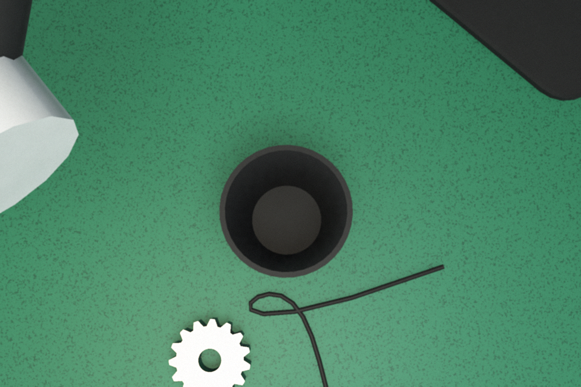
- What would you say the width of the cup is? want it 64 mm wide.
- 71 mm
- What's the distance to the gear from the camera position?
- 413 mm
